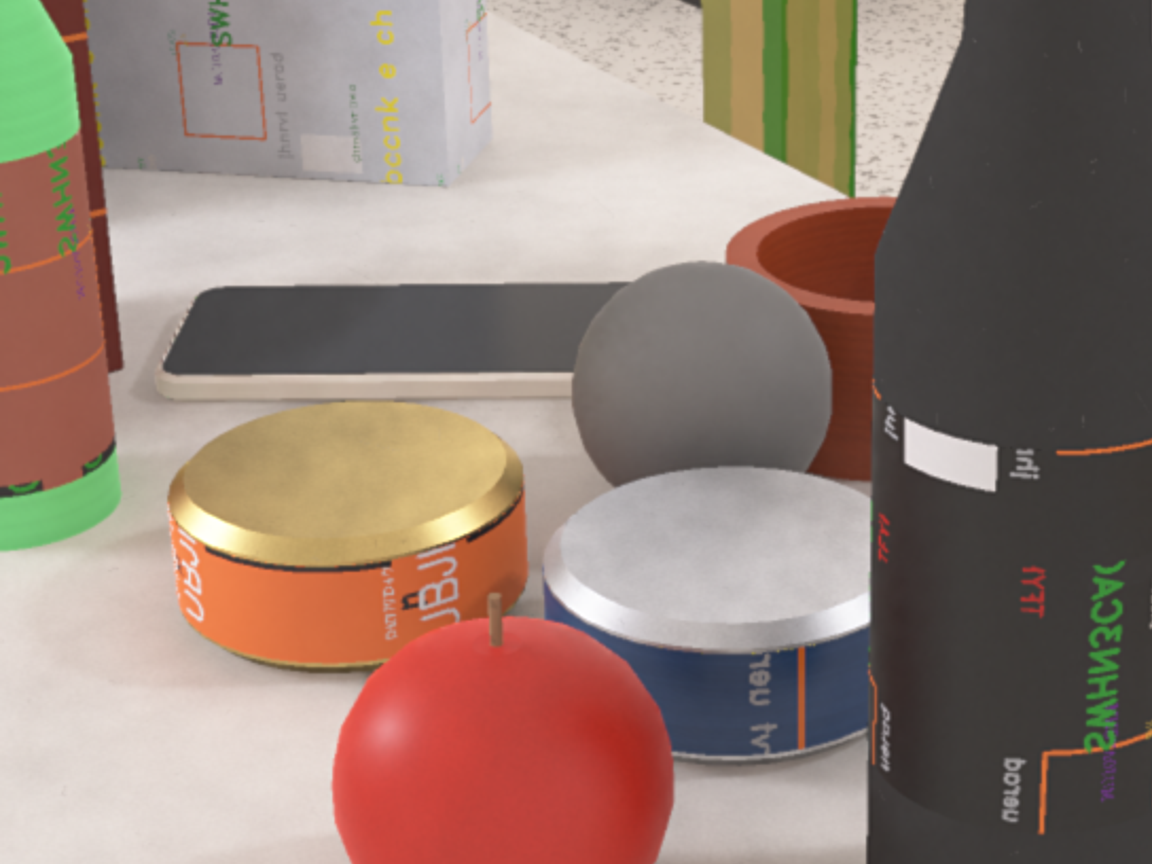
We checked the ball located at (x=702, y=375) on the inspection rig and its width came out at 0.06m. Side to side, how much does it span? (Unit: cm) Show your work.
Physical span = 6.0 cm (from the question)
Answer: 6.0 cm
